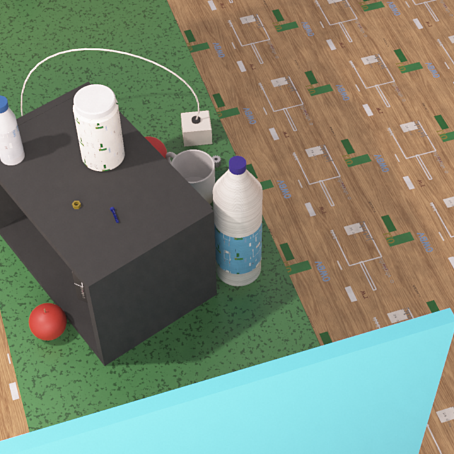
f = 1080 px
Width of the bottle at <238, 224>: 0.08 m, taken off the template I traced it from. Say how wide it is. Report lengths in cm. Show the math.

Real size ≈ 8.0 cm (your figure)
No estimate is needed, so the answer is 8.0 cm.
